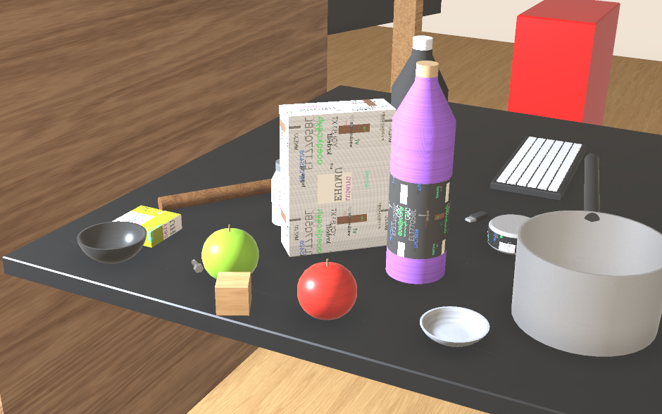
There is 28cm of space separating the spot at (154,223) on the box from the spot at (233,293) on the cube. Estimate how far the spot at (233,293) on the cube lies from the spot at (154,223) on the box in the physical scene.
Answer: Going straight from the spot at (154,223) on the box to the spot at (233,293) on the cube covers 28cm.
